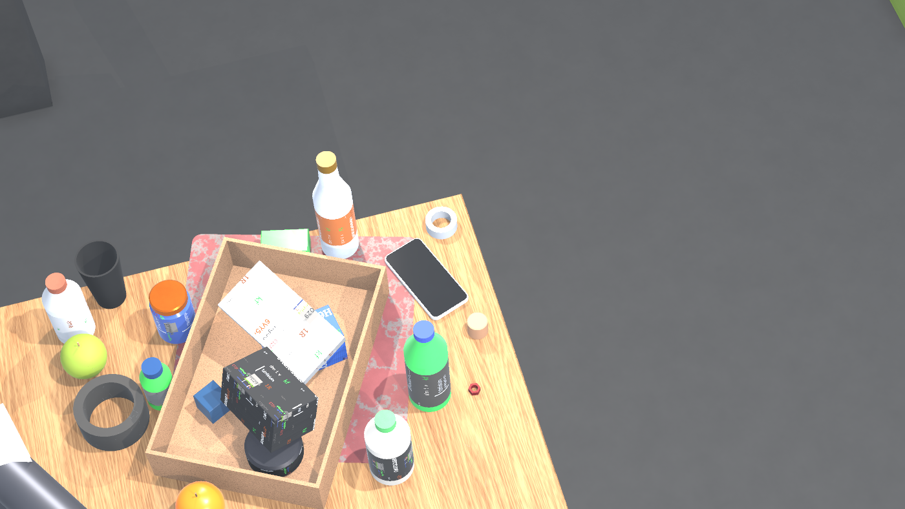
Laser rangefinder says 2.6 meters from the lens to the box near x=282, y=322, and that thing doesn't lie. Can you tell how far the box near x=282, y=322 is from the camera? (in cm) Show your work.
Distance from the camera = 260.0 cm, as given
There's nothing to calculate: the depth is 260.0 cm.
